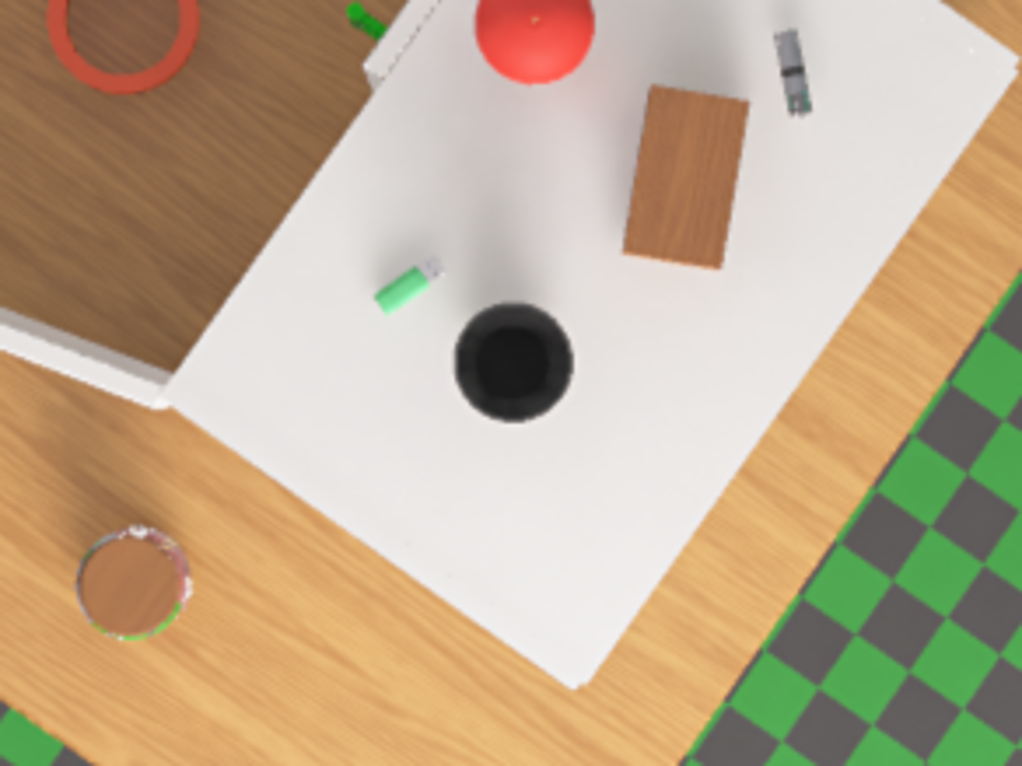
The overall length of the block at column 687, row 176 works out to 0.1 meters.
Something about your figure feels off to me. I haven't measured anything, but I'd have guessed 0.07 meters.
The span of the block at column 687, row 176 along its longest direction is 0.1 meters.
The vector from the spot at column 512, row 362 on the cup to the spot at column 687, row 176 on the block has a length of 0.16 meters.
